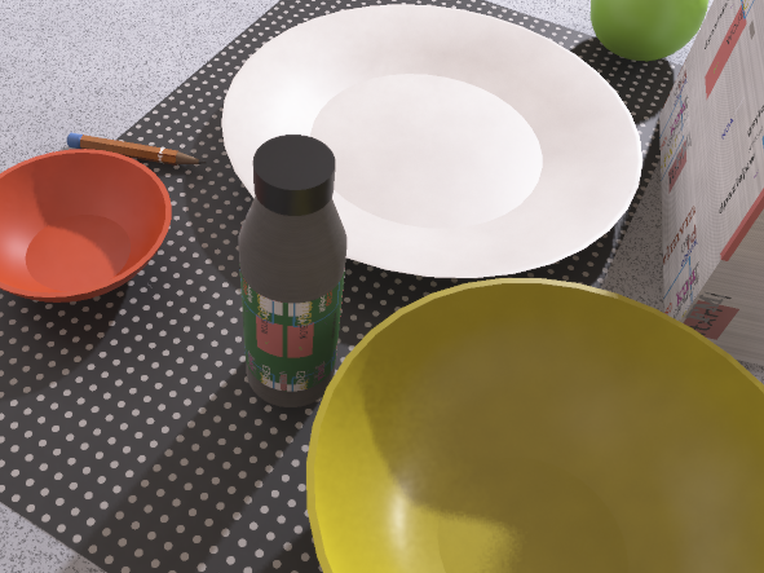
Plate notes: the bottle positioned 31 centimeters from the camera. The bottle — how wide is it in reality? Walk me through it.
Distance from the camera ≈ 31.0 cm, as given
Edges: (241, 270), (344, 270)
Size in pixels = 344 - 241 = 103 px
Focal length ≈ 780 px
Real size = distance from the camera · size in pixels / focal length = 31.0 · 103 / 780 = 4.1 cm
